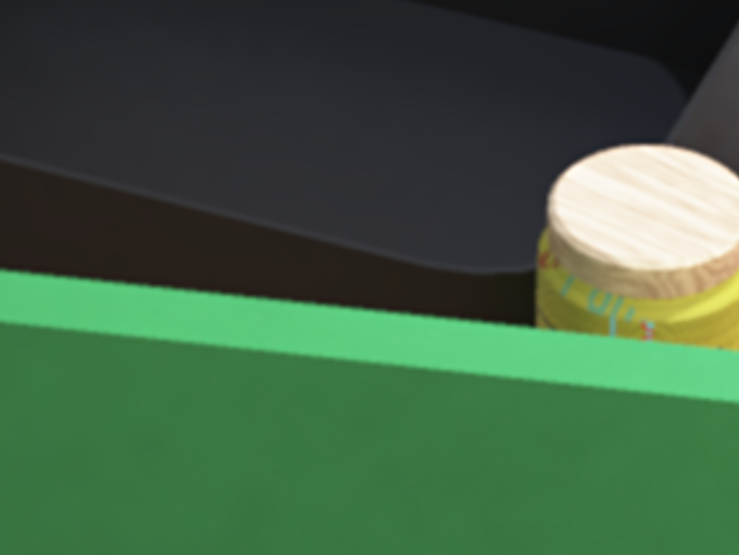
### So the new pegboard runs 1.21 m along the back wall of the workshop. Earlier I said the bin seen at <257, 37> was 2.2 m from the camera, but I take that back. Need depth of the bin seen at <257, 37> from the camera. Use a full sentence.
Seen from the camera, the bin seen at <257, 37> lies at a depth of 2.35 m.

